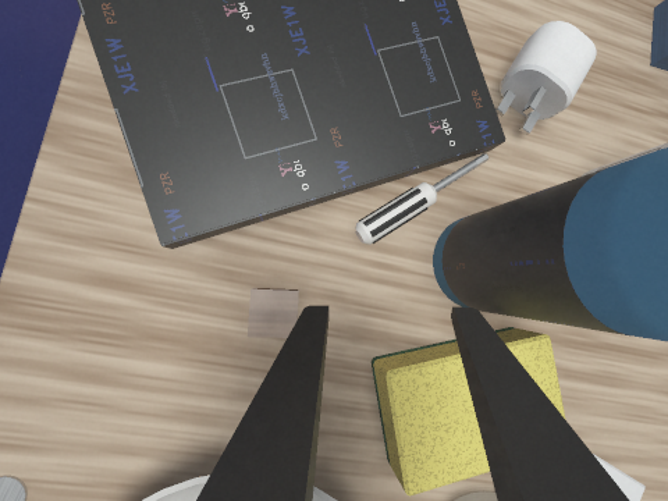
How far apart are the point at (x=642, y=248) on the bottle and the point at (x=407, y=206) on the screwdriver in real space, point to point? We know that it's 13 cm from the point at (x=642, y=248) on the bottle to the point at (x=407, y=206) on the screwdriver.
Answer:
It's 13 cm.
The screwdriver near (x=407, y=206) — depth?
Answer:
21.6 cm from the camera.
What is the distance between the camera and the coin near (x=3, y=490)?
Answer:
The depth is 19.2 cm.
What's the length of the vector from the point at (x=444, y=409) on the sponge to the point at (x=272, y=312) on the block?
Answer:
Straight line: 10.4 cm.
